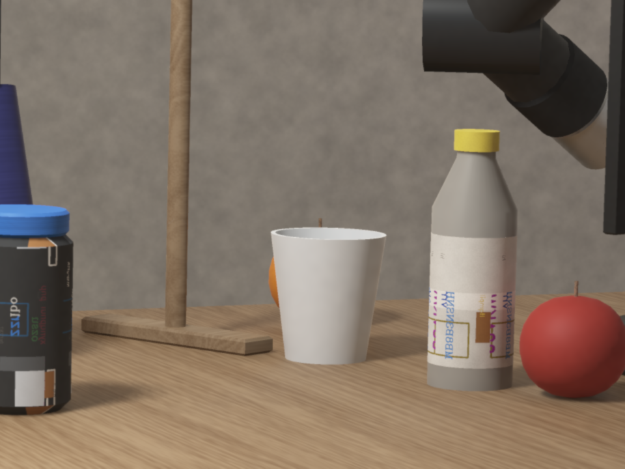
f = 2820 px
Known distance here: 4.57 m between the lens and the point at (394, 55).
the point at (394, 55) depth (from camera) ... 4.57 m
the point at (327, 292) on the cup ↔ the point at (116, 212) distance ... 2.8 m
